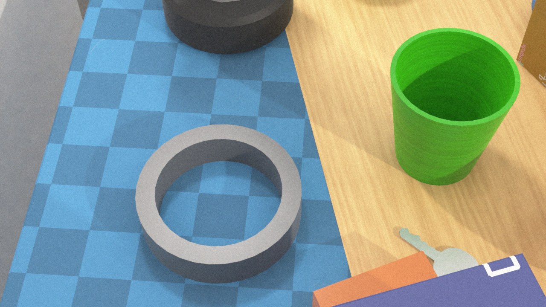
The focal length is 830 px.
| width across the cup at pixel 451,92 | 7 cm |
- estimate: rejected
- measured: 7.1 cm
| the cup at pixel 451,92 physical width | 7.1 cm |
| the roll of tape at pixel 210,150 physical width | 9.9 cm |
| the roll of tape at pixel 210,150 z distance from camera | 53.2 cm |
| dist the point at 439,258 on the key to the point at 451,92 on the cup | 11.1 cm |
